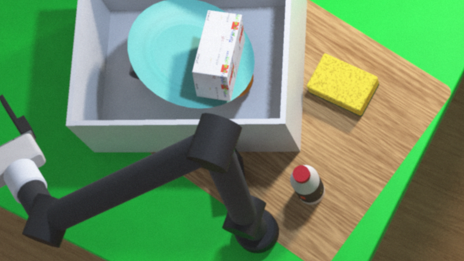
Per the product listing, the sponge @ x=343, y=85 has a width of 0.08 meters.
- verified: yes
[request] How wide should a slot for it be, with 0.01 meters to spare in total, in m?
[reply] 0.09
